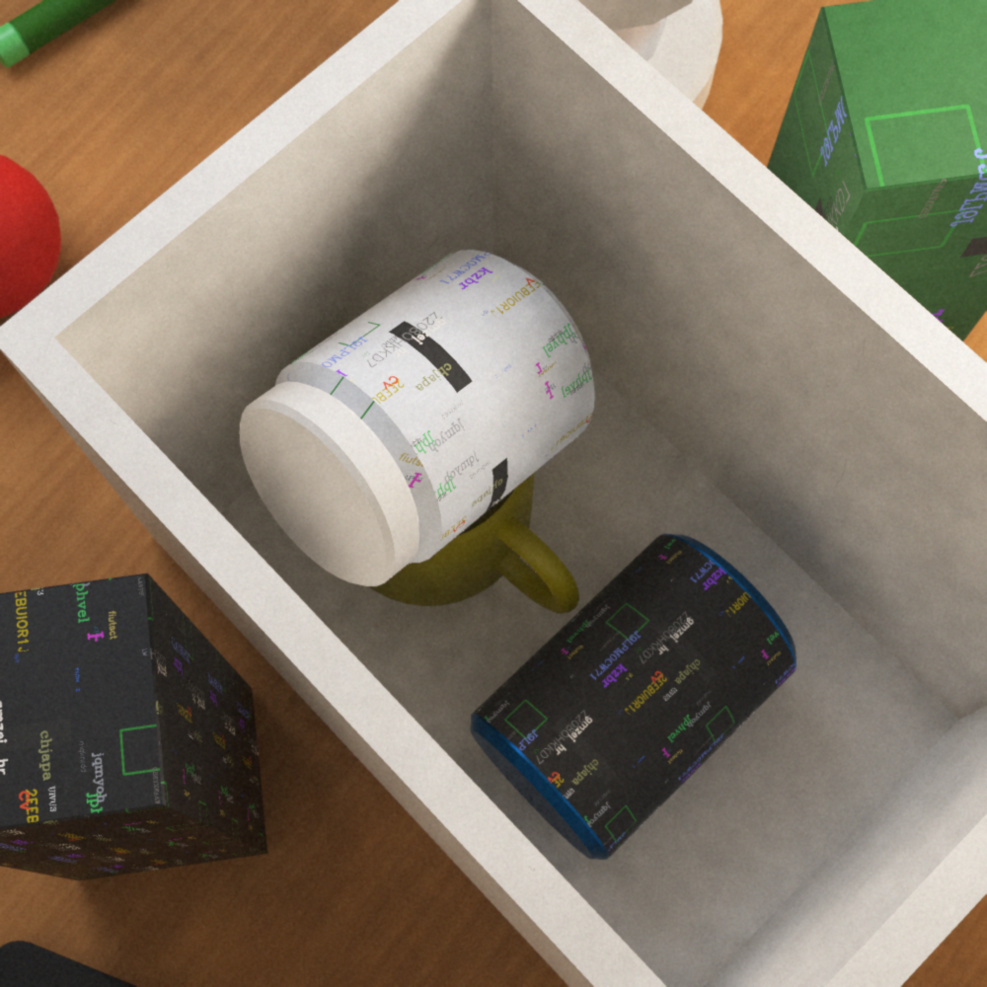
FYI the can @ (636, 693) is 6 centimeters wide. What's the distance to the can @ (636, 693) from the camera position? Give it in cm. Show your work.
Actual size = 6.0 cm (your figure)
Opposite edges: (568, 621), (706, 759)
Apparent size = √((706 - 568)² + (759 - 621)²) = 195 px
Focal length ≈ 1550 px
Depth = focal length × actual size / apparent size = 1550 × 6.0 / 195 = 47.7 cm
